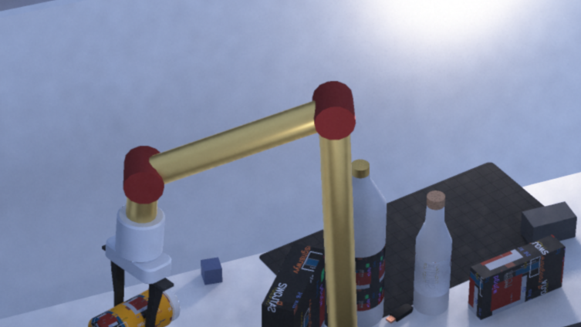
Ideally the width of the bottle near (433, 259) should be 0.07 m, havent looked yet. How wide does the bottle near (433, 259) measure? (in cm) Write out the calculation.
Depth ≈ 359.7 cm
Edges: (415, 252), (450, 253)
Span in pixels = √((450 − 415)² + (253 − 252)²) = 35 px
Focal length ≈ 2180 px
True span = depth × span in pixels ÷ focal length = 359.7 × 35 ÷ 2180 = 5.8 cm
